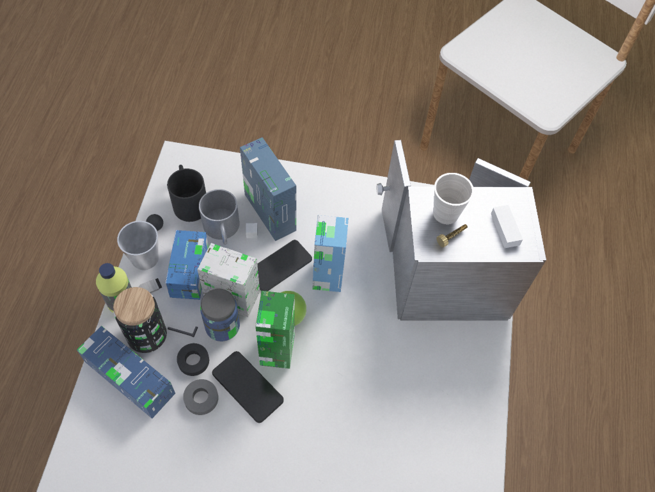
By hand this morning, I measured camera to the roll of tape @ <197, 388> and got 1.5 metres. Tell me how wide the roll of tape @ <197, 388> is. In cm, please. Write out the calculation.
Distance ≈ 150.0 cm (your figure)
Endpoints: (184, 402), (217, 391)
Apparent size = √((217 − 184)² + (402 − 391)²) = 35 px
Focal length ≈ 730 px
True size = distance × apparent size / focal length = 150.0 × 35 / 730 = 7.2 cm
